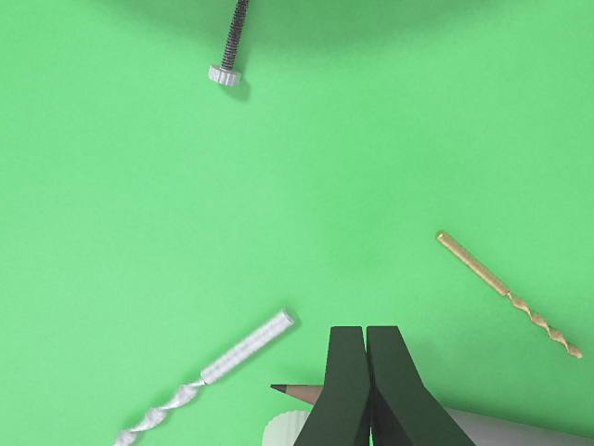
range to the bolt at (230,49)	11.7 centimeters
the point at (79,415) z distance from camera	17.1 centimeters
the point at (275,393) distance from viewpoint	16.3 centimeters
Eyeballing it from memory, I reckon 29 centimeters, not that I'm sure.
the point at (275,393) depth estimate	16.3 centimeters
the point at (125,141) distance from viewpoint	13.2 centimeters
